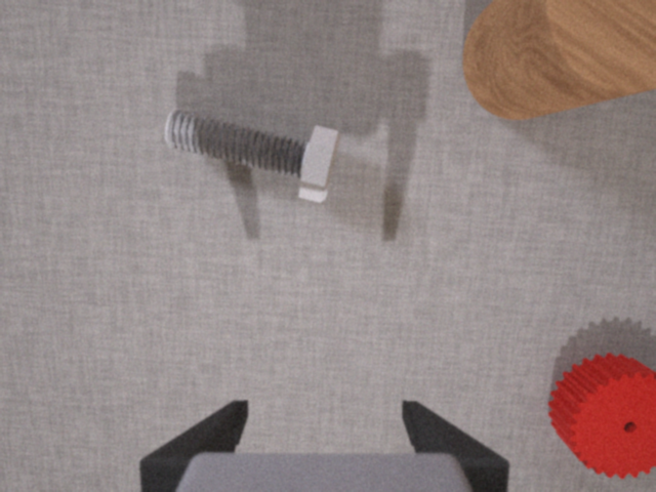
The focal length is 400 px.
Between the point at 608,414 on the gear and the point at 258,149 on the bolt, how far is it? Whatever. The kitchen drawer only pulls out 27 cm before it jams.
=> About 18.6 cm
